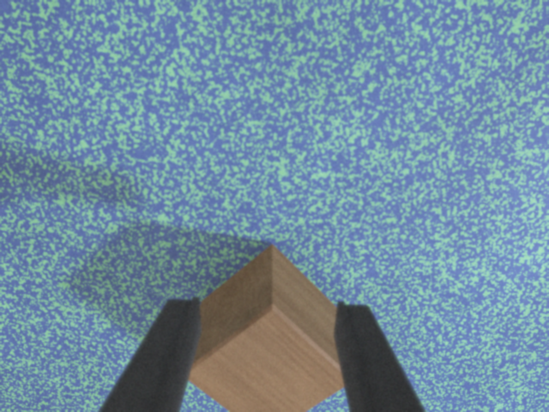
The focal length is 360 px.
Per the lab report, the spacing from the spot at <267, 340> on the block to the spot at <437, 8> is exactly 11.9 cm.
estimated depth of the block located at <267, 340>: 11.2 cm
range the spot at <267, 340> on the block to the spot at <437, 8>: 11.9 cm
